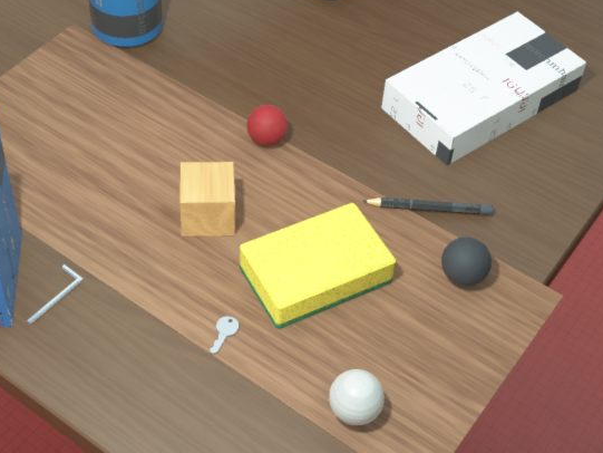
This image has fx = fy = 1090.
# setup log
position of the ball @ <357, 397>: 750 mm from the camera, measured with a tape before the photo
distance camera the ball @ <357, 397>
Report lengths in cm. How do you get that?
Depth ≈ 75.0 cm (given)
So the depth is 75.0 cm.
